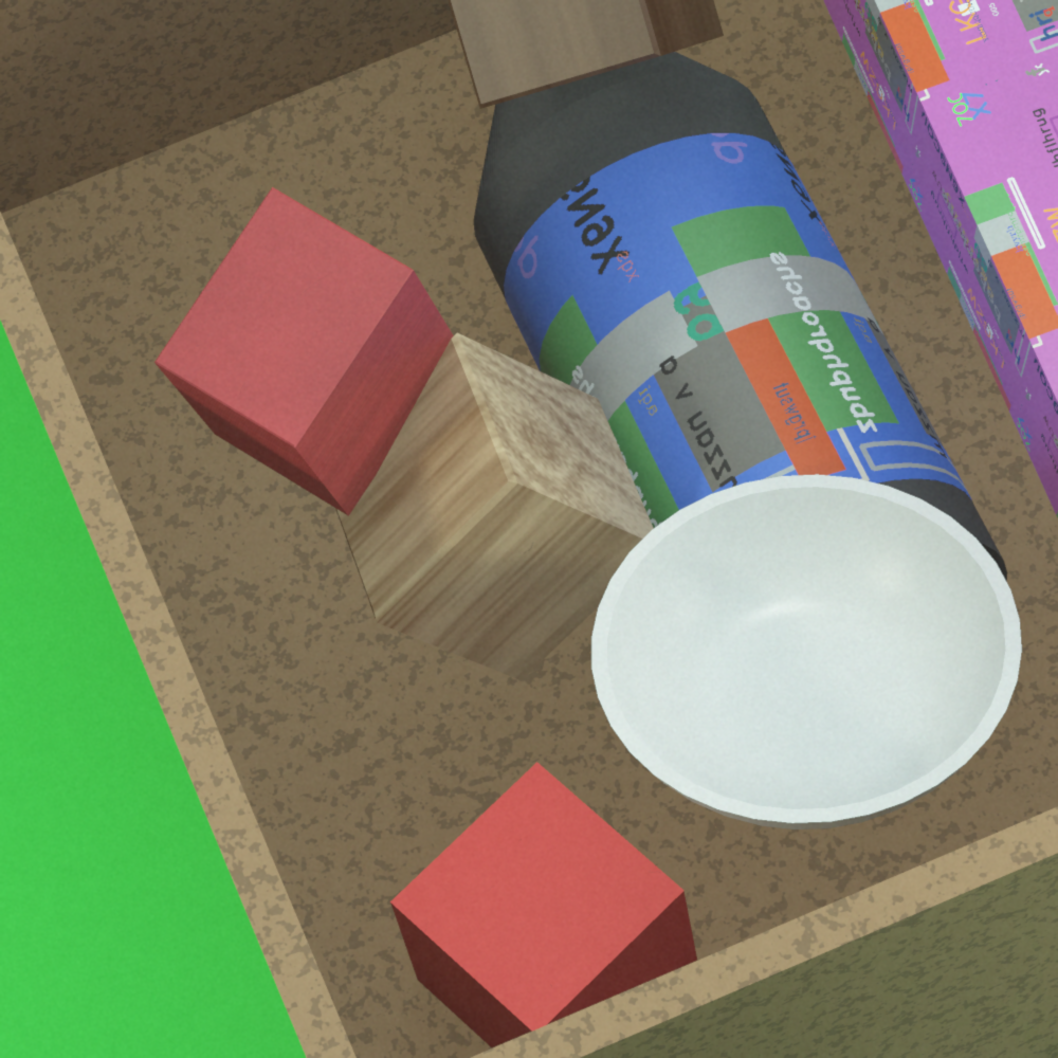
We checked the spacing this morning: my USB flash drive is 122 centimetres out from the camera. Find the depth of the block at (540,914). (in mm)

866 mm

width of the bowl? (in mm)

81 mm

